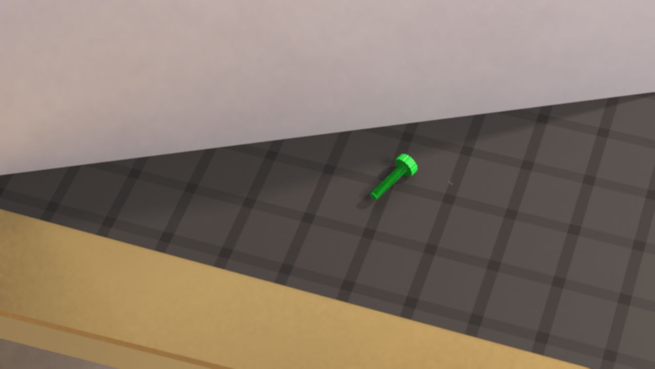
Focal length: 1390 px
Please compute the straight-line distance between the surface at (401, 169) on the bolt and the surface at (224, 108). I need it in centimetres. 10
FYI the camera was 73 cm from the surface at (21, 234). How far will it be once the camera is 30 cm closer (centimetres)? 43
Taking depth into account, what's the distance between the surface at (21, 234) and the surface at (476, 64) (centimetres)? 26
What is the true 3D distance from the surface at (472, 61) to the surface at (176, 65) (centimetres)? 15
